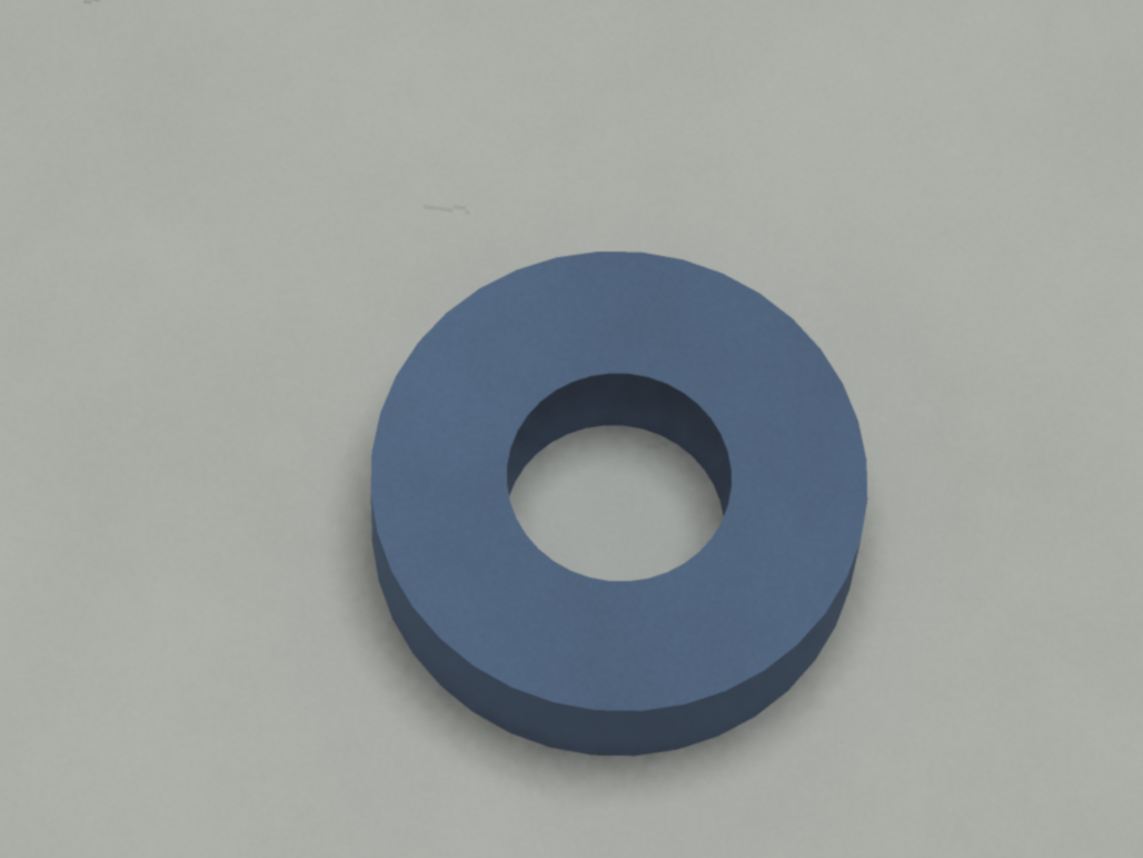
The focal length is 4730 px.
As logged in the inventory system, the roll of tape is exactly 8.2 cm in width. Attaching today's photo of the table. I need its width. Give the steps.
Real size = 8.2 cm (as stated)
Answer: 8.2 cm
